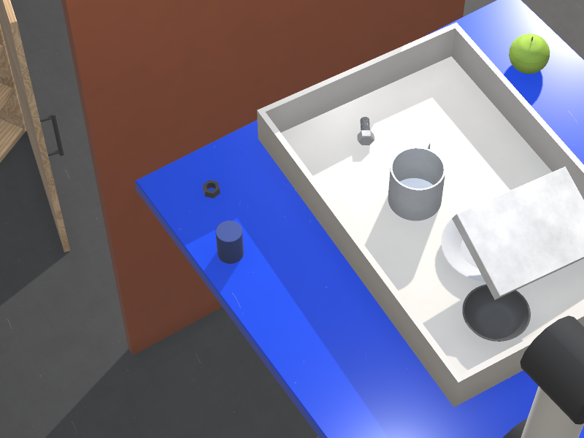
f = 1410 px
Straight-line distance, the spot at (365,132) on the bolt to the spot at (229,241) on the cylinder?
The distance is about 33 centimetres.
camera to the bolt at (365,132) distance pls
It's roughly 239 centimetres from the lens.
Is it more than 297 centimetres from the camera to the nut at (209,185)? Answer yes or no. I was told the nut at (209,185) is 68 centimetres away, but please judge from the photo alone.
no
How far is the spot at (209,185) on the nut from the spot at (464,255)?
Straight line: 44 centimetres.
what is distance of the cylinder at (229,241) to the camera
About 222 centimetres from the camera.
